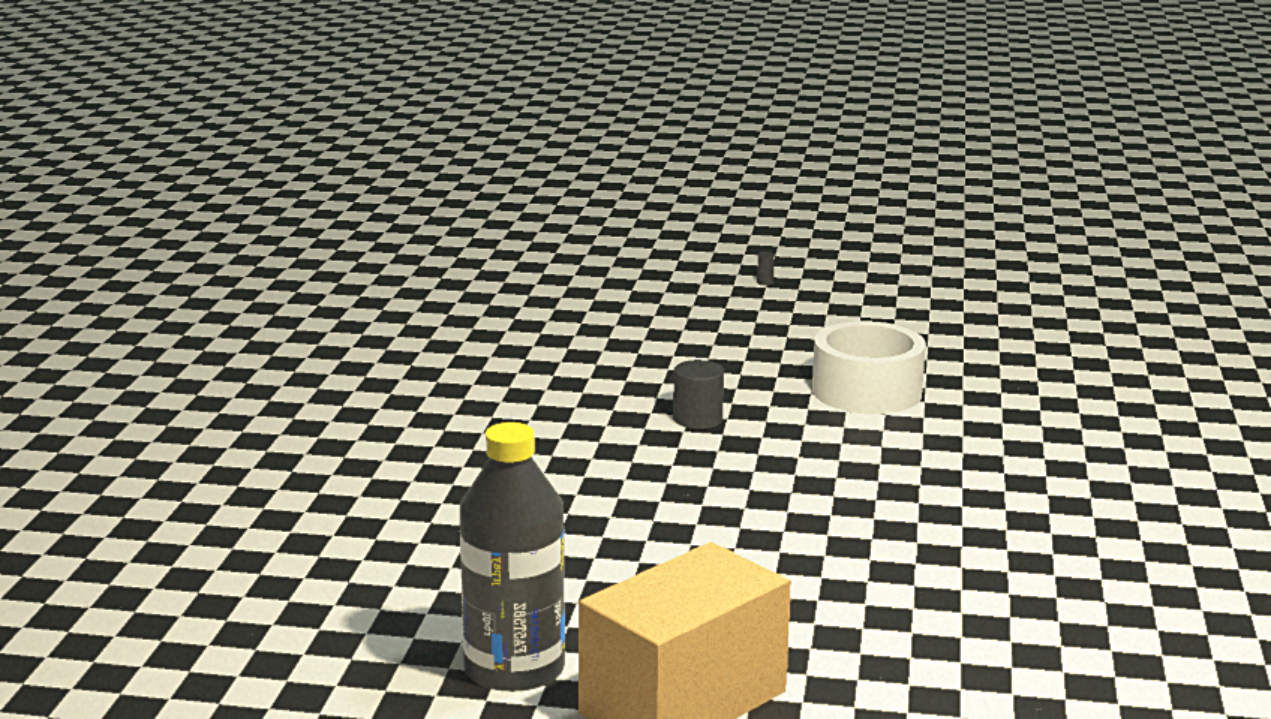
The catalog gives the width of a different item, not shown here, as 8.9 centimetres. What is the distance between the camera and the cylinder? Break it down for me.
Physical size ≈ 4.1 cm
Edge pixels: (673, 393), (723, 393)
Apparent size = 723 − 673 = 50 px
Focal length ≈ 1870 px
Distance = focal length × physical size / apparent size = 1870 × 4.1 / 50 = 153.3 cm
